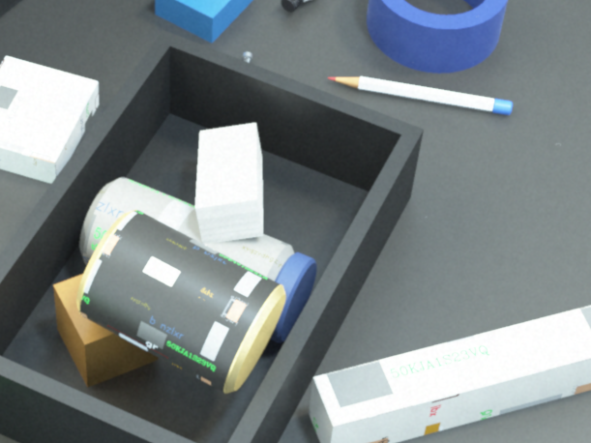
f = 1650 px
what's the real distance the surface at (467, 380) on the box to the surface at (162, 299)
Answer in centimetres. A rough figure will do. About 21 cm
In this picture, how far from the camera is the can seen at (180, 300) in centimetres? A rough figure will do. About 97 cm
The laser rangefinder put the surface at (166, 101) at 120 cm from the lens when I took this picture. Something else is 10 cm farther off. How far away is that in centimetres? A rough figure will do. 130 cm
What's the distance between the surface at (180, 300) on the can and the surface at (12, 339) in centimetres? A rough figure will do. About 17 cm
